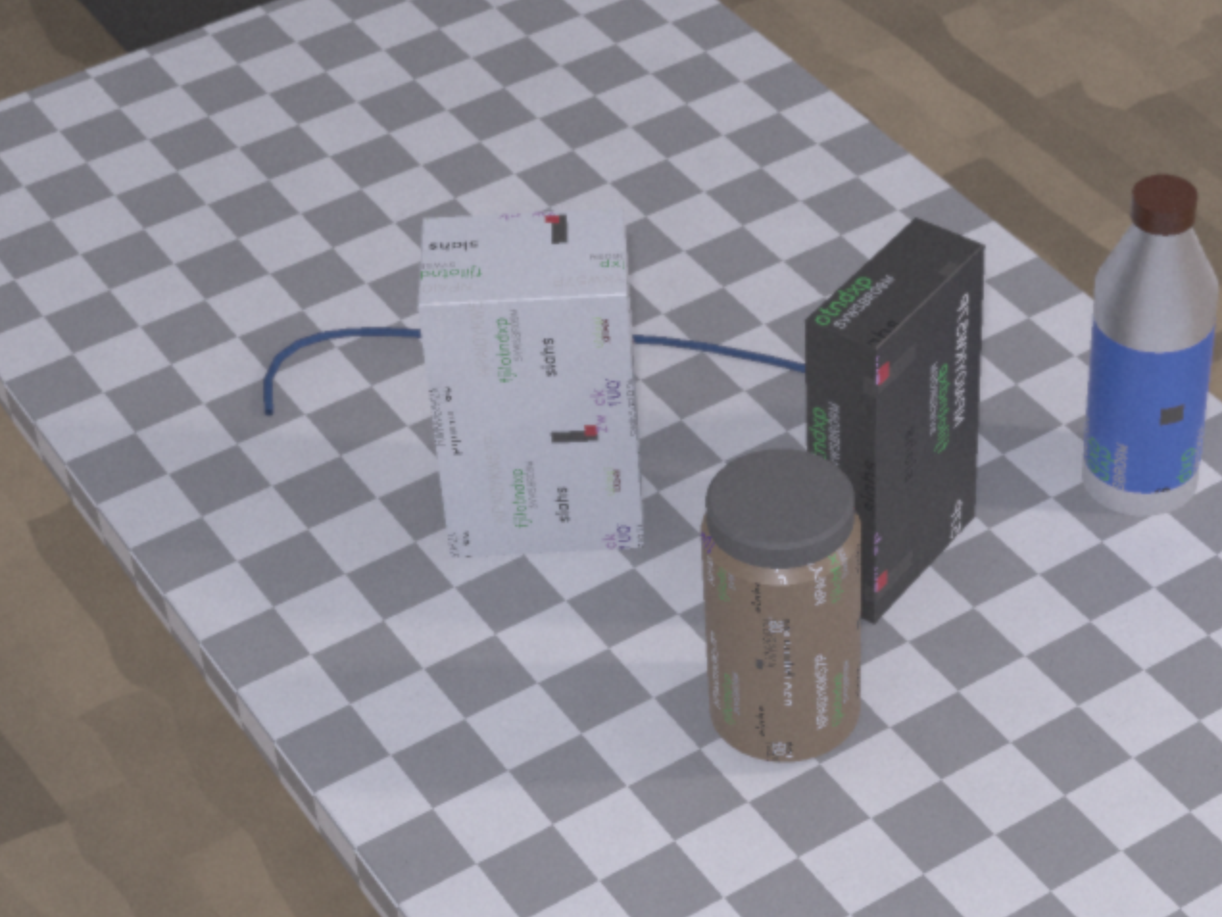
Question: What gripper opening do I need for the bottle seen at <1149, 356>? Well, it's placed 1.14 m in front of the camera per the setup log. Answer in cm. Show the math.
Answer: Depth ≈ 114.0 cm (from the question)
Endpoints: (1092, 340), (1211, 350)
Span in the image = sqrt((1211 - 1092)^2 + (350 - 340)^2) = 119 px
Focal length ≈ 2870 px
Real span = depth * span in the image / focal length = 114.0 * 119 / 2870 = 4.7 cm
